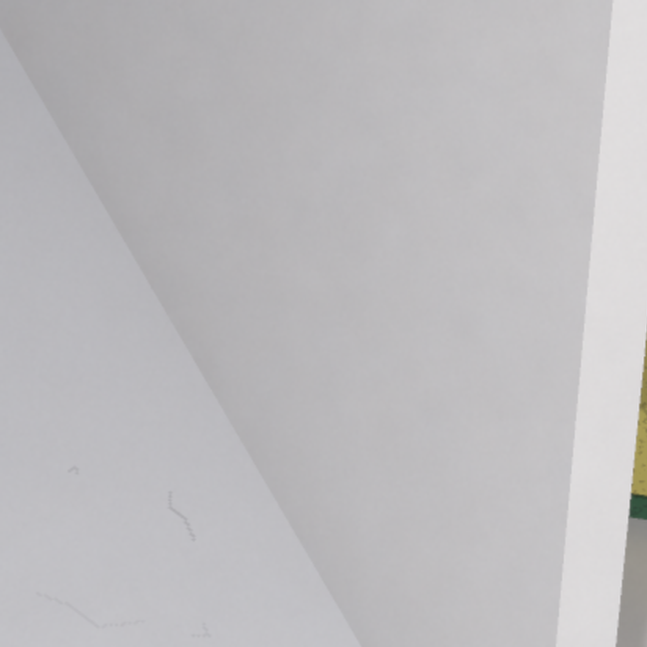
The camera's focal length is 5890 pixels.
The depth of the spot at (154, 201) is 123 cm.
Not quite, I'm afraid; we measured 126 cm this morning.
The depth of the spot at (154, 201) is 126 cm.
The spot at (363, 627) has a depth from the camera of 120 cm.
